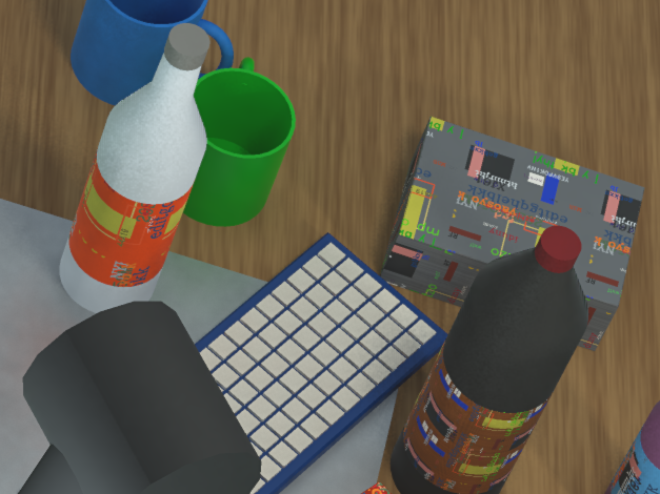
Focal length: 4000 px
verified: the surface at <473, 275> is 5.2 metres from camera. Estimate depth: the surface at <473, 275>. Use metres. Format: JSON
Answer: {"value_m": 5.2}
